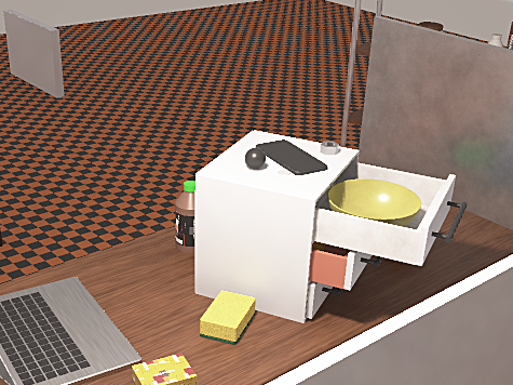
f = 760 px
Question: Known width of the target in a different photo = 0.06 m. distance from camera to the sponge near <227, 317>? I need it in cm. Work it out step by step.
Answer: True span ≈ 8.1 cm
Endpoints: (205, 311), (248, 322)
Span in pixels = √((248 − 205)² + (322 − 311)²) = 44 px
Distance = focal length × true span ÷ span in pixels = 760 × 8.1 ÷ 44 = 139.9 cm
